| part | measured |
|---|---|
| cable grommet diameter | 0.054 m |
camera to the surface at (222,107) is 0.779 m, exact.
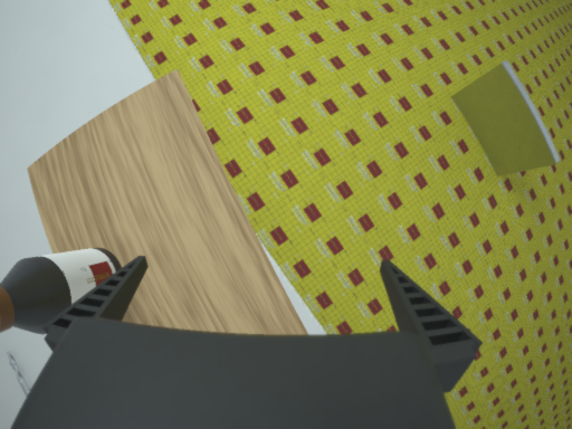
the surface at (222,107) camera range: 0.779 m.
